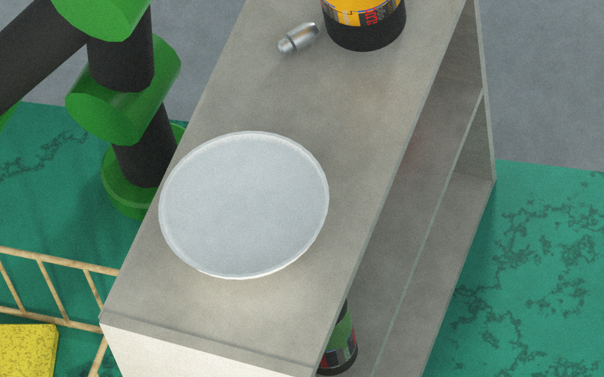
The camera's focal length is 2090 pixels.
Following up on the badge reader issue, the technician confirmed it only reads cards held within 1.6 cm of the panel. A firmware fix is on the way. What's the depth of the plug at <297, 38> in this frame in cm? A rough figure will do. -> 192
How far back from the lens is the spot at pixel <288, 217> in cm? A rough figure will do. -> 184
